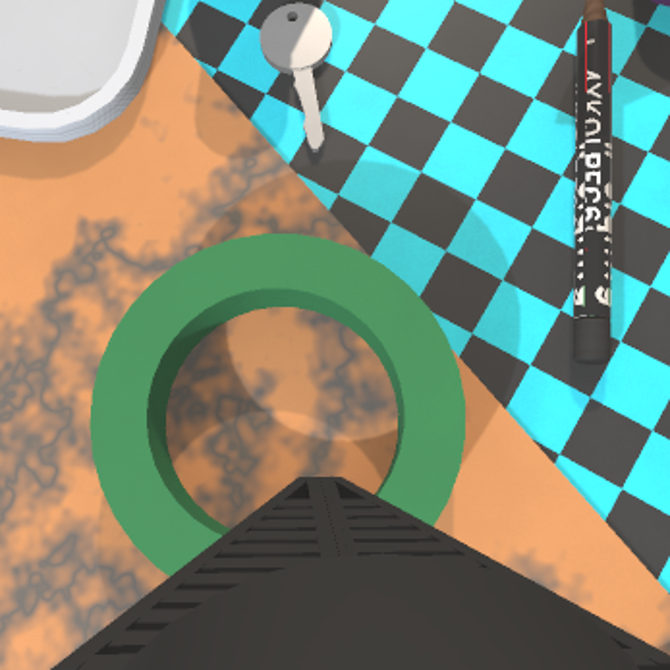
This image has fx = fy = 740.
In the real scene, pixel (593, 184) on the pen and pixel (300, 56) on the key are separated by 10.8 cm, point to point.
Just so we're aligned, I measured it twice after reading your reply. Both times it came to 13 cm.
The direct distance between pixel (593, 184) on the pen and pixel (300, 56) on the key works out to 13 cm.
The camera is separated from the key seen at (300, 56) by 31.5 cm.
